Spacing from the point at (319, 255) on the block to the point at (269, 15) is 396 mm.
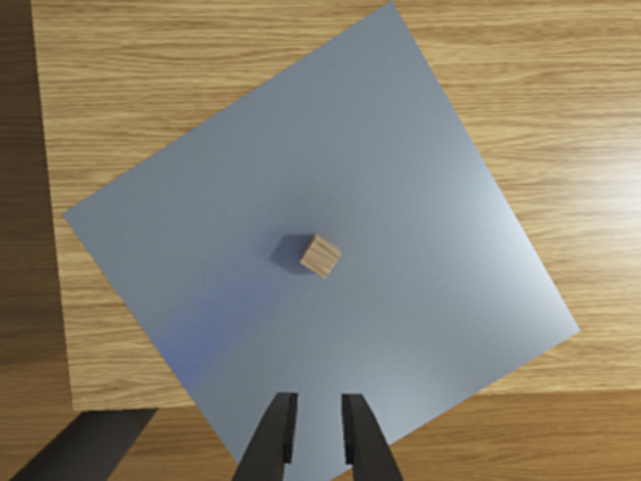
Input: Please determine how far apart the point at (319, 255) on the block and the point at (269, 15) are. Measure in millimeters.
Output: 396 mm
